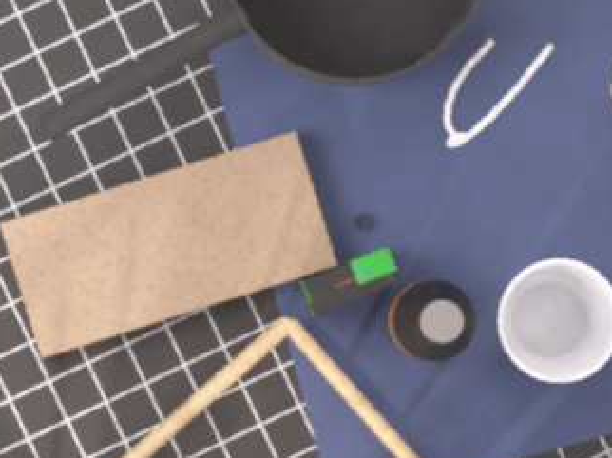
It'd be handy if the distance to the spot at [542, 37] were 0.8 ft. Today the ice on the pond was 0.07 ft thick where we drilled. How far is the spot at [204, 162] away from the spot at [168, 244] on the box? 0.2 ft
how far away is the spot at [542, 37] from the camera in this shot 10.6 ft
